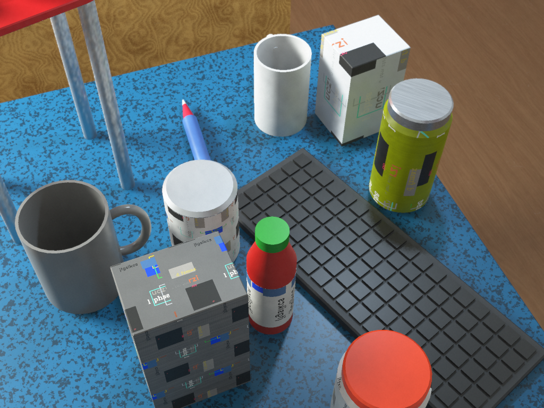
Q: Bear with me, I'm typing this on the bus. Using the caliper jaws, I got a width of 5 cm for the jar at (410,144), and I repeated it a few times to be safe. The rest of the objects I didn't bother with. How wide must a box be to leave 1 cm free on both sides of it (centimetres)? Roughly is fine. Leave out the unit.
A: 7
